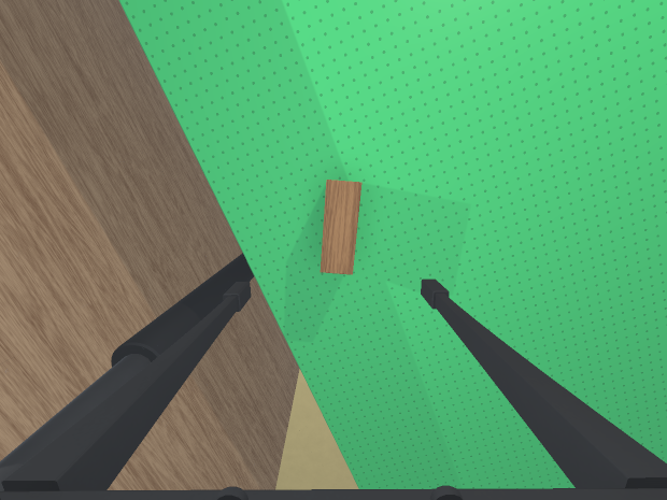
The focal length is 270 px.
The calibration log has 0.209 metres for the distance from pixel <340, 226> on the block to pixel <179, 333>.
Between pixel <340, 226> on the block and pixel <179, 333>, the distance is 0.209 metres.
